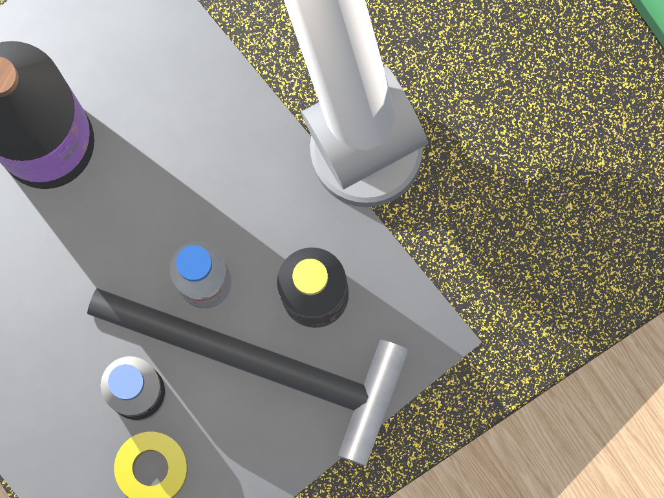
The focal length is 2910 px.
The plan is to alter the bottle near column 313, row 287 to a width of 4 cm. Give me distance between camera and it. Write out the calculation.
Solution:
Physical size ≈ 5.9 cm
Edges: (280, 295), (346, 279)
Size in the image = √((346 - 280)² + (295 - 279)²) = 68 px
Distance from the camera = focal length · physical size / size in the image = 2910 · 5.9 / 68 = 252.5 cm
